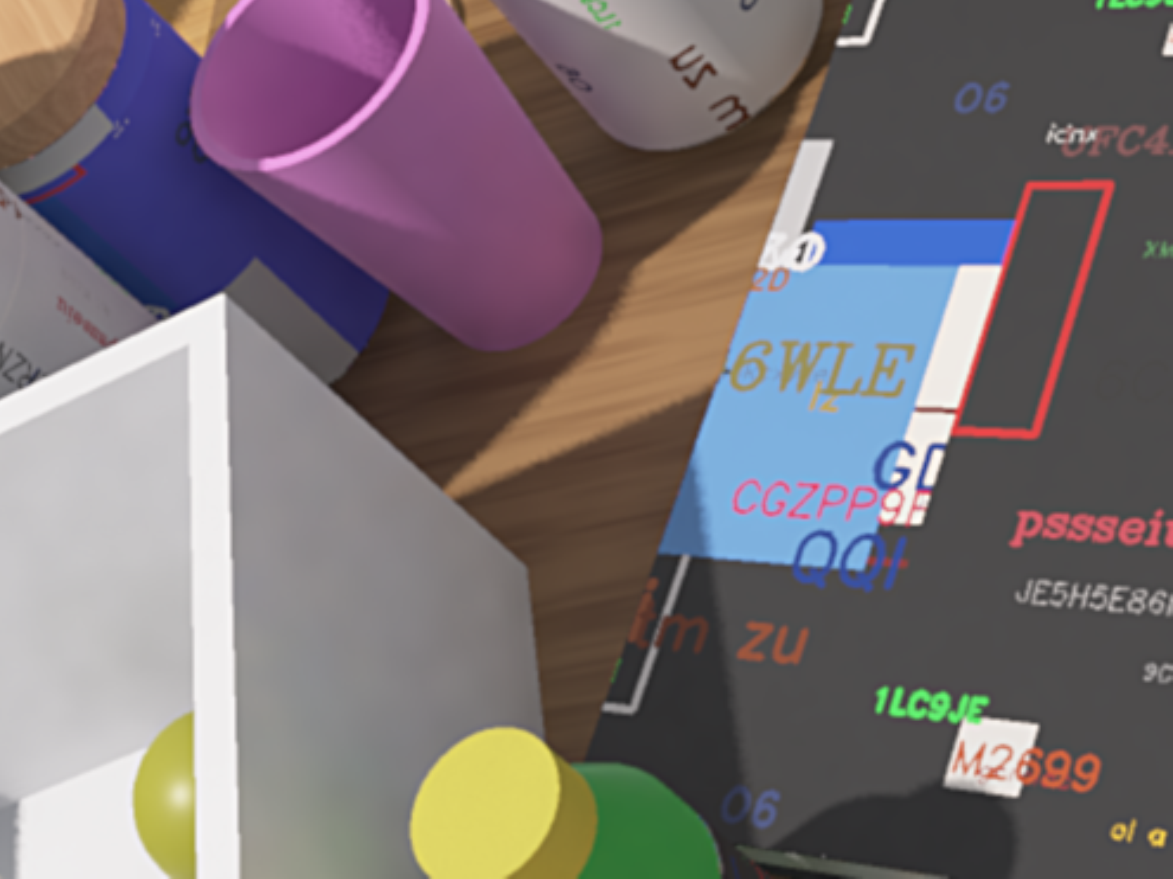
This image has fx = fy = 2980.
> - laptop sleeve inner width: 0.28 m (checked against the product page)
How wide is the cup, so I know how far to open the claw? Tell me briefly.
Something like 0.057 m.
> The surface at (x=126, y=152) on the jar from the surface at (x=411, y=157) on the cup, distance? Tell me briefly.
Estimated: 0.068 m.
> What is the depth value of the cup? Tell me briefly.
0.666 m.
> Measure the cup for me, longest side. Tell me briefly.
0.107 m or so.
